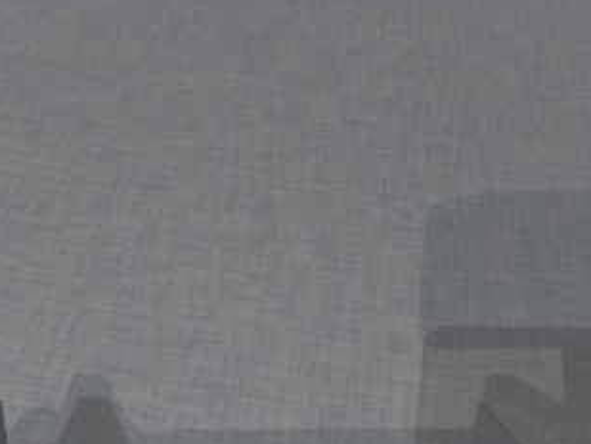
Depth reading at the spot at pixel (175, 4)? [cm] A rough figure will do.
32 cm
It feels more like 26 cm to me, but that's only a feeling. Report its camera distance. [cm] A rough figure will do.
32 cm
